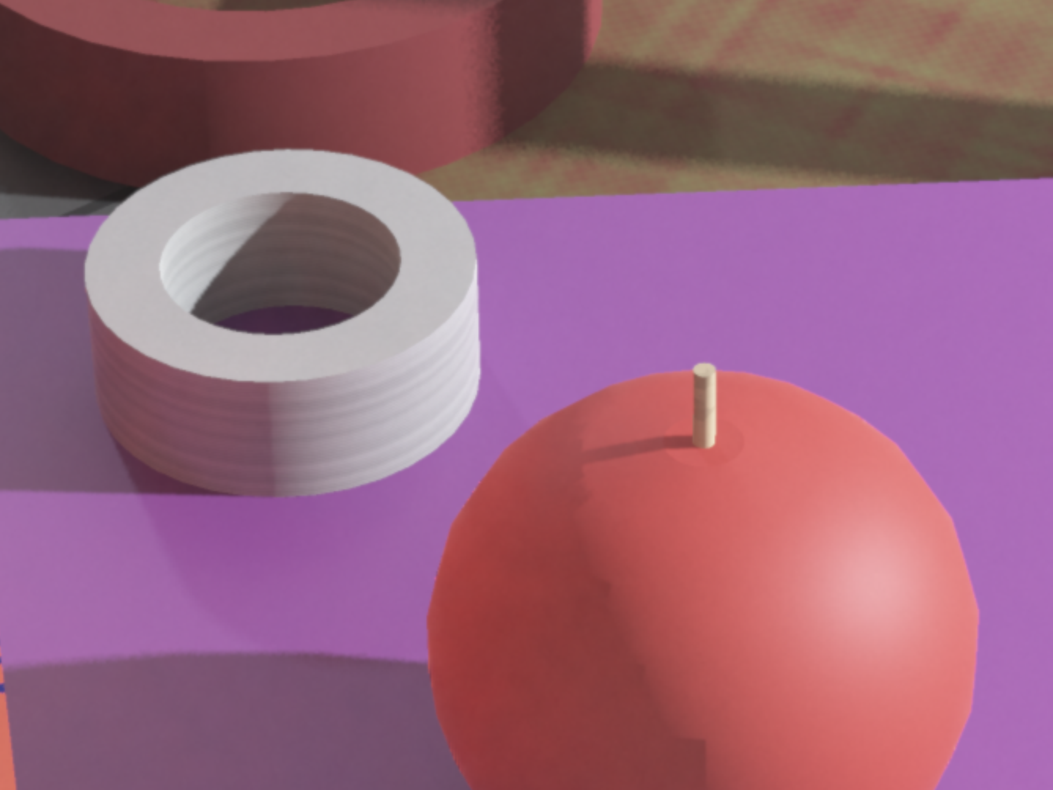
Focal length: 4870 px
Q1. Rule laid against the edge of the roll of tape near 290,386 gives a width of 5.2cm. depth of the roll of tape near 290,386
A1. The camera is 64.2cm from the roll of tape near 290,386.

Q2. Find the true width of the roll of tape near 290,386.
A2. No need to estimate: it's 5.2cm.

